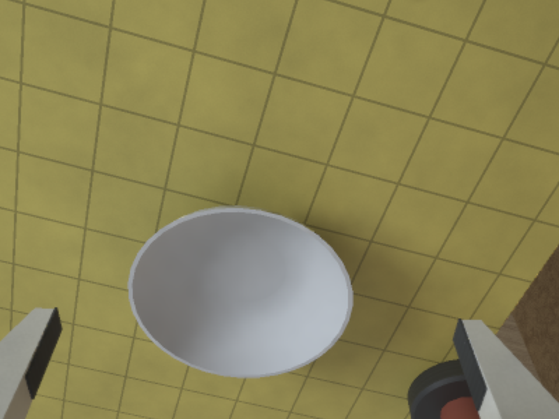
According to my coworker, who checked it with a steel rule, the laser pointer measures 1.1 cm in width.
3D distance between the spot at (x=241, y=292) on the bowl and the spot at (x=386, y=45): 21 cm
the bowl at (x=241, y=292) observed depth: 46 cm
